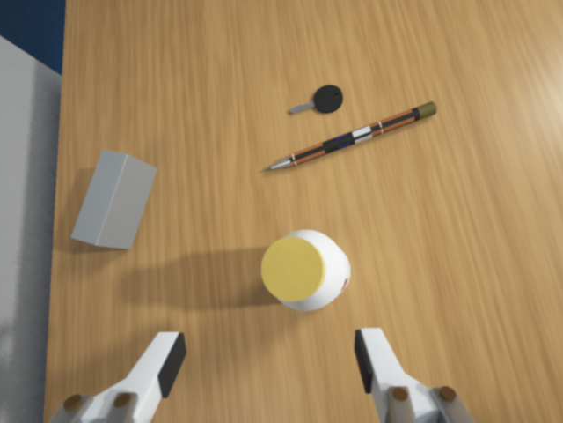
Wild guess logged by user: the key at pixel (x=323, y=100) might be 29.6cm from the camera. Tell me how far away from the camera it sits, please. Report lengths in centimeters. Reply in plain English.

It's roughly 26.4cm from the lens.

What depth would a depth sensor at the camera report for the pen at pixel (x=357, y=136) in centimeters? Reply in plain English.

Looks like 24.2cm.

